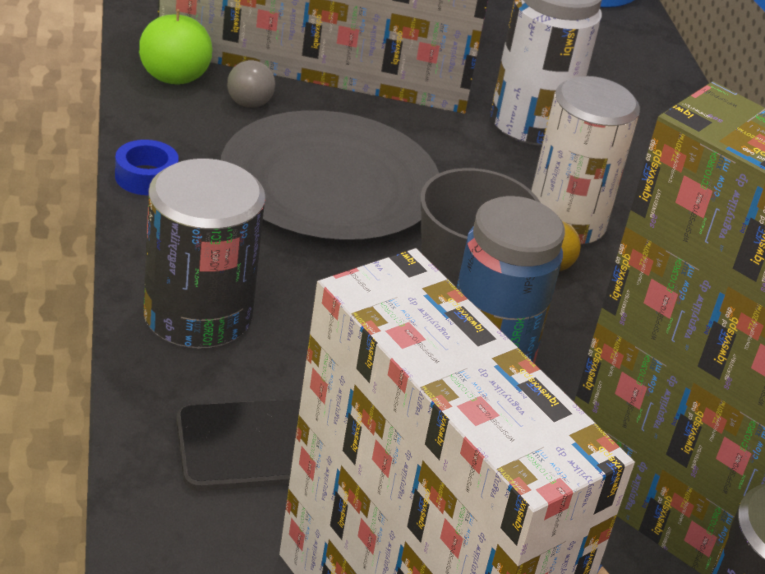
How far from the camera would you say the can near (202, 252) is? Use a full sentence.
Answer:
The camera is separated from the can near (202, 252) by 89.5 cm.
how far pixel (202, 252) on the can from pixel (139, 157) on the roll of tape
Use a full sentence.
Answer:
The vector from pixel (202, 252) on the can to pixel (139, 157) on the roll of tape has a length of 23.1 cm.
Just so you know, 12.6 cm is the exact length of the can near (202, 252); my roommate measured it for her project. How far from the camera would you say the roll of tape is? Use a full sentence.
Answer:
The z-distance from the camera to the roll of tape is 109.4 cm.
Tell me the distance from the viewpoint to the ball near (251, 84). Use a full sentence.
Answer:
The ball near (251, 84) has a depth from the camera of 116.6 cm.
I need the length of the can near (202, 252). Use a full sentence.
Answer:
The true length of the can near (202, 252), not its pixel size, is 12.6 cm.
